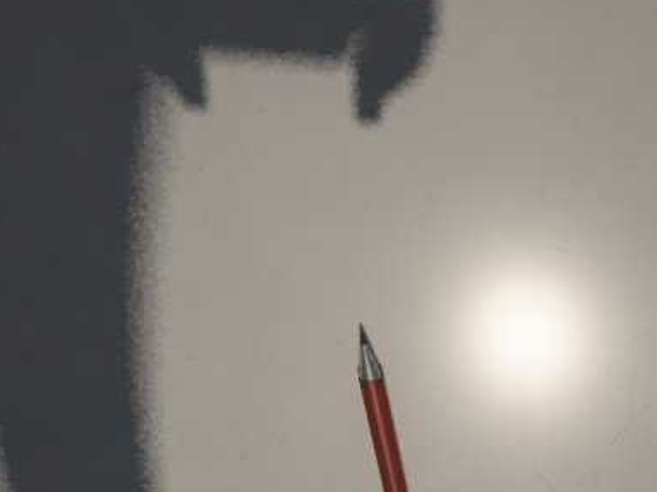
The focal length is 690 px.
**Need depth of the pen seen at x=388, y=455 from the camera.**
245 millimetres

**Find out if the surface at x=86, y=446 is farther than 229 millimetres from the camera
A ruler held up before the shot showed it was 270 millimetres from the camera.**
yes

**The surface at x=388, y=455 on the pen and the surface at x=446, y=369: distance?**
37 millimetres

